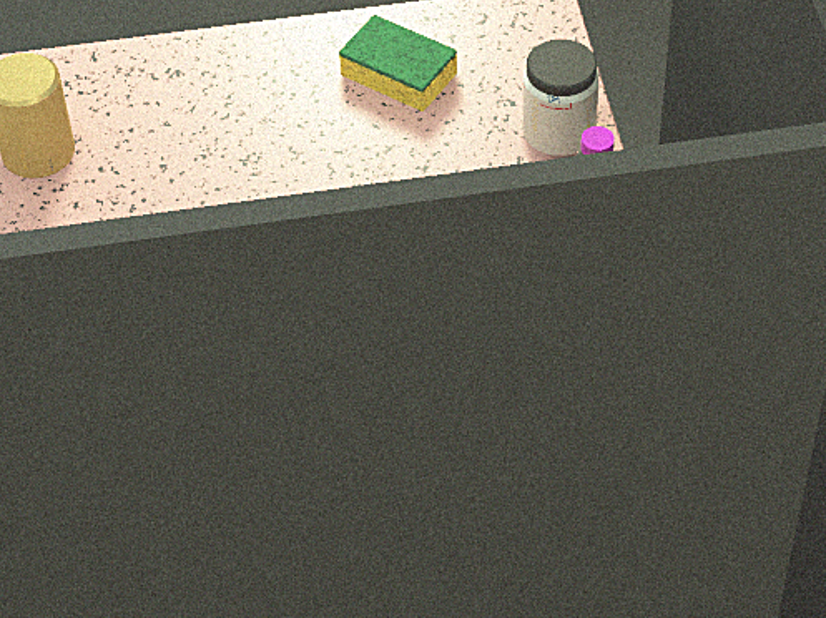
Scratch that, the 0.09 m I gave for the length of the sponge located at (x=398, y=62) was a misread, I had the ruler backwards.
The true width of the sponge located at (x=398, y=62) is 0.08 m.
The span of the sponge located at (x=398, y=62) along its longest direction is 0.11 m.
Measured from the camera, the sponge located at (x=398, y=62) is 2.13 m away.
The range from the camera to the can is 2.01 m.
